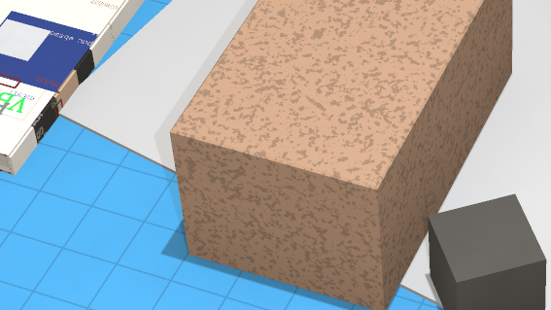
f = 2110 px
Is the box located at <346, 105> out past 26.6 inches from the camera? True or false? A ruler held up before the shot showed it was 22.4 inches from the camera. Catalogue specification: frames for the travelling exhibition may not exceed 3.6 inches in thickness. false
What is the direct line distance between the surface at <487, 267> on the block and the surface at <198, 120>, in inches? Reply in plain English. Straight line: 3.4 inches.
